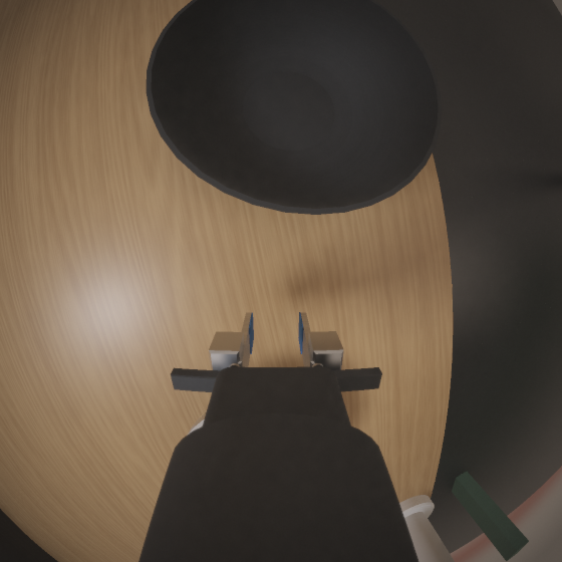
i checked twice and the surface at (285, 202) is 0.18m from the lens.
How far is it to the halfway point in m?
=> 0.09
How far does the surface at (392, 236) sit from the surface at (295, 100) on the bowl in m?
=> 0.158
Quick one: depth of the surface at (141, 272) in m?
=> 0.228
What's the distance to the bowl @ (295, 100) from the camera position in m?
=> 0.214
